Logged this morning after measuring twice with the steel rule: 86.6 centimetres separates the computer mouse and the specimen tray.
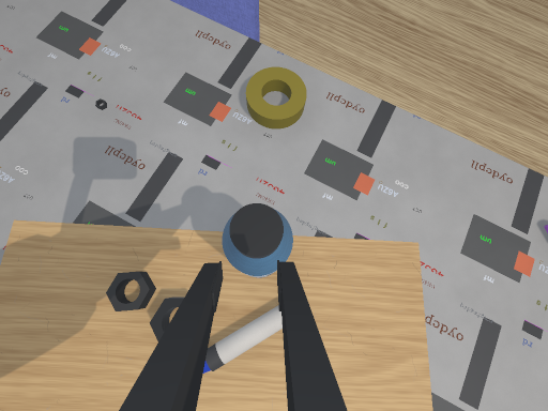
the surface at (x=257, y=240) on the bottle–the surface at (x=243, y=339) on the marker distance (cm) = 12.6
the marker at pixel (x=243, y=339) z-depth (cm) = 23.7
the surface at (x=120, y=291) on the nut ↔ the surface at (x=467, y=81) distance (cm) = 173.1
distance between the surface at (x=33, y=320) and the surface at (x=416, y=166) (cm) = 39.9
